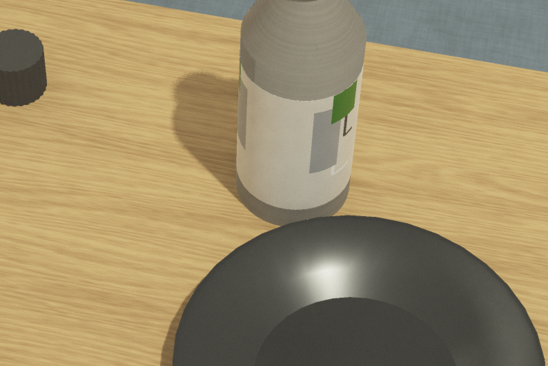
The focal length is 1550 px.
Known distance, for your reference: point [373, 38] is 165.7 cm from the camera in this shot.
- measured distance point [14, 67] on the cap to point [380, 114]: 16.2 cm
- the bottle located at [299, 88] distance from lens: 58.3 cm
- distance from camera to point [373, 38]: 165.7 cm
